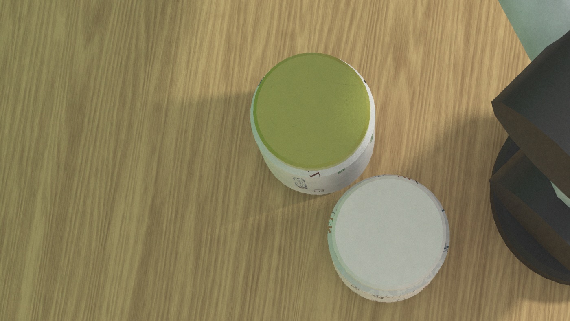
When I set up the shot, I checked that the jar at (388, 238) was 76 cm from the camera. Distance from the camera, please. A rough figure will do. 76 cm.
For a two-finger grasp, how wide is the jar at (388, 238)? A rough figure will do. Approx. 5 cm.
